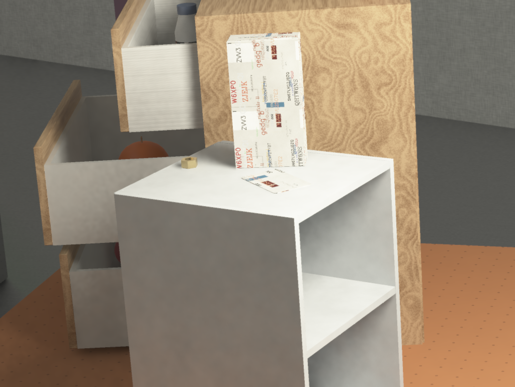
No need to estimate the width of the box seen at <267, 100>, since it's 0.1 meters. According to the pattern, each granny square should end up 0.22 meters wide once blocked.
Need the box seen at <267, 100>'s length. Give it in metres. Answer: 0.2
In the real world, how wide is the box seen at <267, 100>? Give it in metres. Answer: 0.1
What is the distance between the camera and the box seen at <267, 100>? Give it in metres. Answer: 2.2
